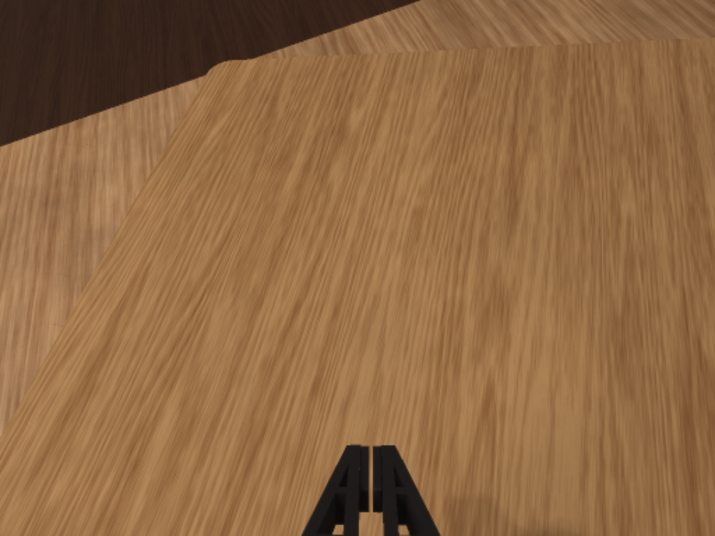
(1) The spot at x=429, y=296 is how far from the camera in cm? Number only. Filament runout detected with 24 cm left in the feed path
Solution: 28
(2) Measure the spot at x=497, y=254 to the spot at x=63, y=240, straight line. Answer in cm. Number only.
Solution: 26.4
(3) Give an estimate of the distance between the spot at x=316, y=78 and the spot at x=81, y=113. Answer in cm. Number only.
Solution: 198.5
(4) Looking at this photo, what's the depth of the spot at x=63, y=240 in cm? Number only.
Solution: 35.9
